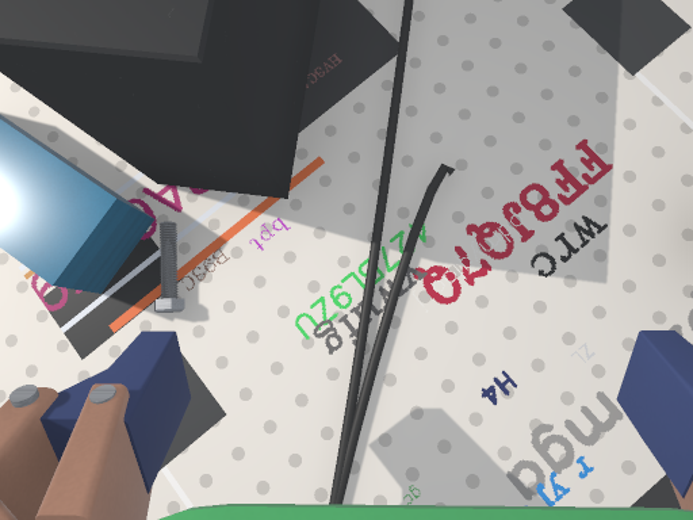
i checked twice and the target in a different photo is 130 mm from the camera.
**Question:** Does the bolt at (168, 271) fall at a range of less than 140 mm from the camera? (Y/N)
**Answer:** N

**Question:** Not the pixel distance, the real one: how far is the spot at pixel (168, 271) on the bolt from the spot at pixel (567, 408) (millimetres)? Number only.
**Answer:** 143

